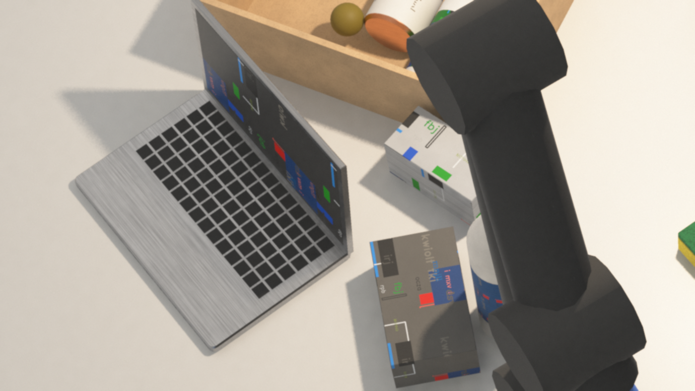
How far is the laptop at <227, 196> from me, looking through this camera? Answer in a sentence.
Its depth is about 317 centimeters.
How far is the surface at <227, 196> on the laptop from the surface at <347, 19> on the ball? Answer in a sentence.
That's roughly 26 centimeters.
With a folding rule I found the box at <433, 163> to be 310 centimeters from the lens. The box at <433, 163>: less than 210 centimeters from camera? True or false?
false
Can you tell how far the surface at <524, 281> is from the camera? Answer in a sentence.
That's 235 centimeters.
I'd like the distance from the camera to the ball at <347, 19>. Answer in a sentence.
It's 322 centimeters away.
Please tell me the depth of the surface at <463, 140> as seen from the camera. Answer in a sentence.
The depth is 242 centimeters.
